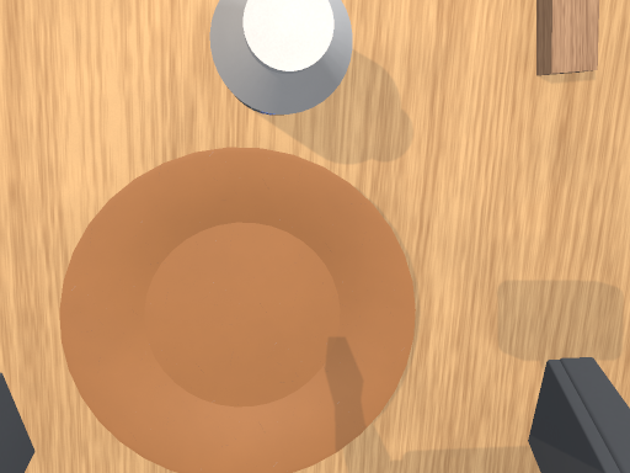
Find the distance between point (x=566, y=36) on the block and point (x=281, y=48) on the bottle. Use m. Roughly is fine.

0.21 m

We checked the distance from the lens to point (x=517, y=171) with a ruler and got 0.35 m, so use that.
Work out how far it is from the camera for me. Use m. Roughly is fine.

0.35 m

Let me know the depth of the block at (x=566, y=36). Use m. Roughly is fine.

0.32 m

